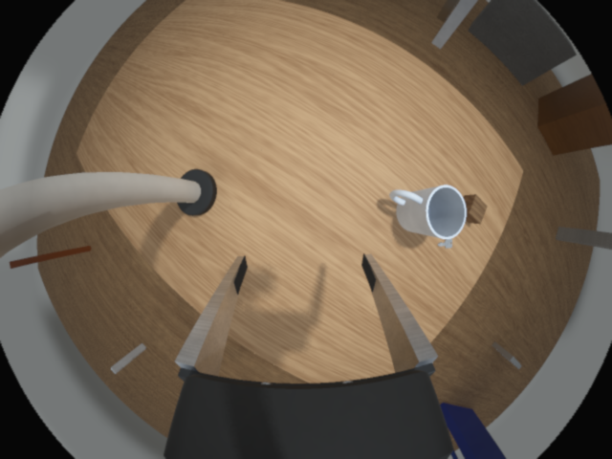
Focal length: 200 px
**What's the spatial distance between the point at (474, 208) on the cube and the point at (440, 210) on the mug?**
88 mm

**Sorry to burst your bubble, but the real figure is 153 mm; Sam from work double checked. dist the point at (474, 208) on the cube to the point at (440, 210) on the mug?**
153 mm

